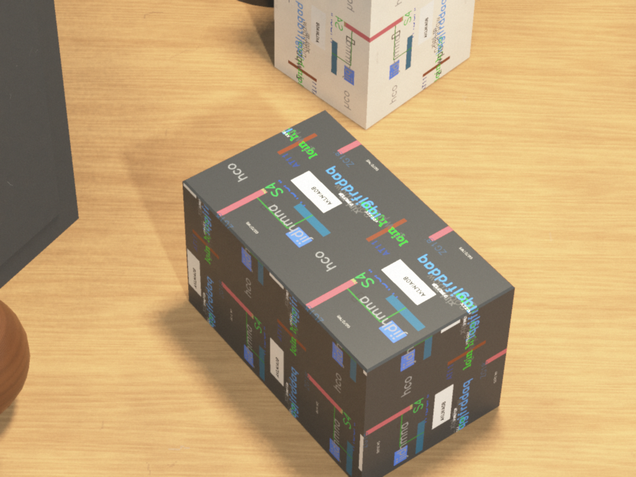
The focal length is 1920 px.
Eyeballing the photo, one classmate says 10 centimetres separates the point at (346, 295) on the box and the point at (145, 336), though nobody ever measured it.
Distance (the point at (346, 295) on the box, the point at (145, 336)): 11.6 centimetres
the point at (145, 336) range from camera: 79.4 centimetres
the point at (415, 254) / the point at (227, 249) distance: 7.5 centimetres
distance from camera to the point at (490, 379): 75.2 centimetres
